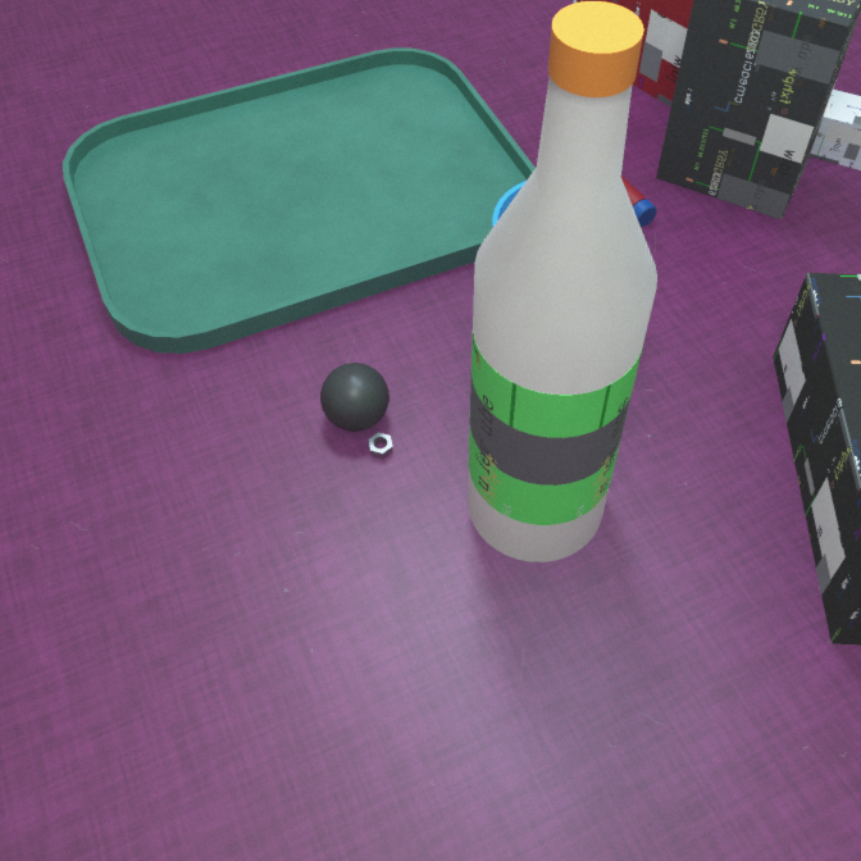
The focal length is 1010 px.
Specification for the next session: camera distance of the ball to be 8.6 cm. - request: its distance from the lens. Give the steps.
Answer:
Actual size ≈ 3.8 cm
Endpoints: (320, 397), (388, 397)
Apparent size = 388 - 320 = 68 px
Distance = focal length * actual size / apparent size = 1010 * 3.8 / 68 = 56.4 cm
